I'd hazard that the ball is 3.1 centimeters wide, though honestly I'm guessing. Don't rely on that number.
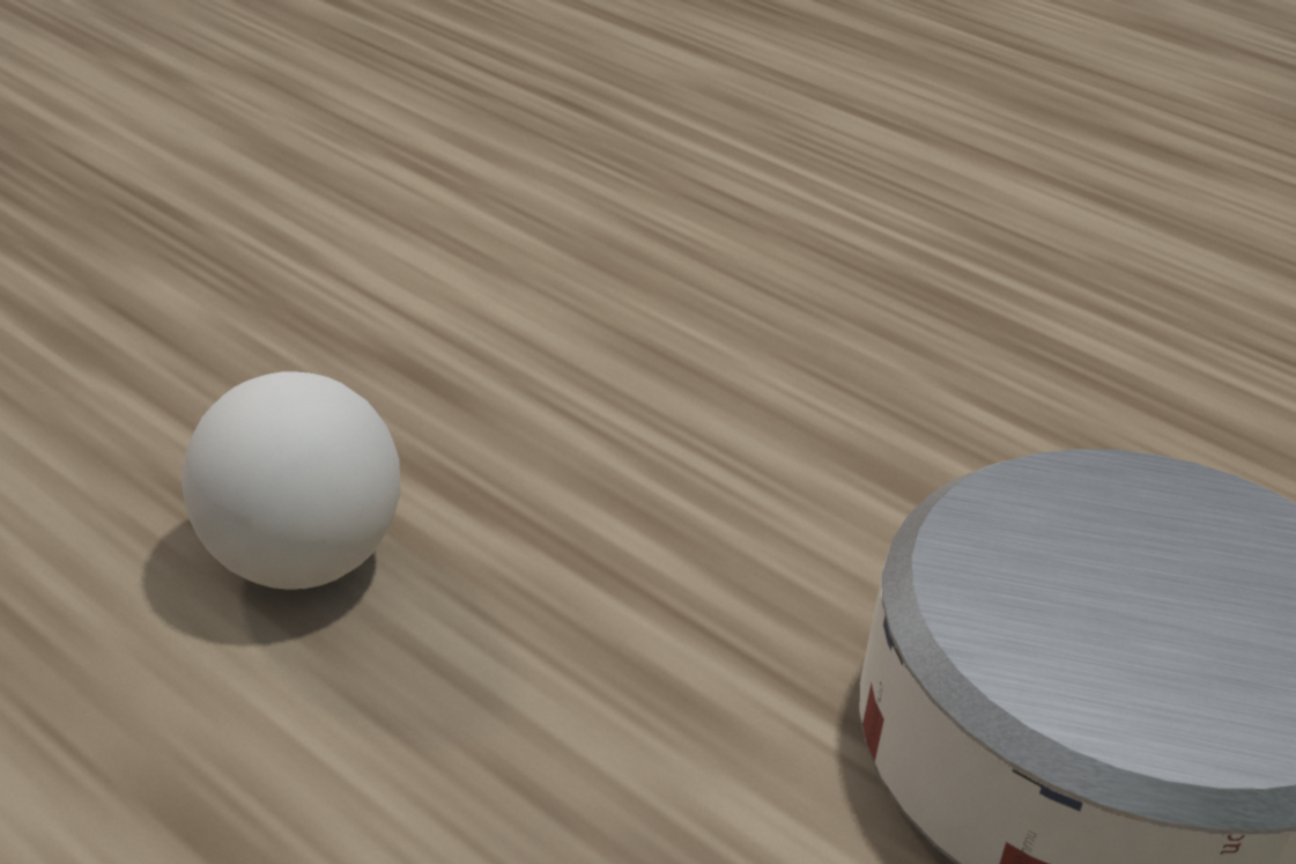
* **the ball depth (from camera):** 29.6 centimeters
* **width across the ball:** 3.9 centimeters
